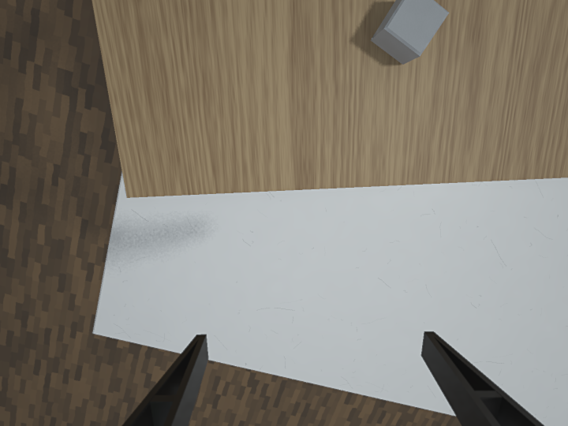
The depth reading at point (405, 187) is 0.284 m.
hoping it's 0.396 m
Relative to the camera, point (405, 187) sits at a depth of 0.284 m.
